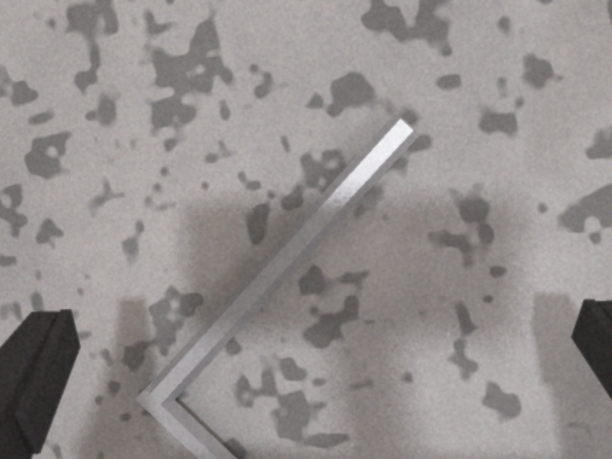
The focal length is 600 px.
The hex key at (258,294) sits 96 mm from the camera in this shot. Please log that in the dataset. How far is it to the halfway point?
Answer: That would be 48 mm.
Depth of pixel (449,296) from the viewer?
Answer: The depth is 97 mm.
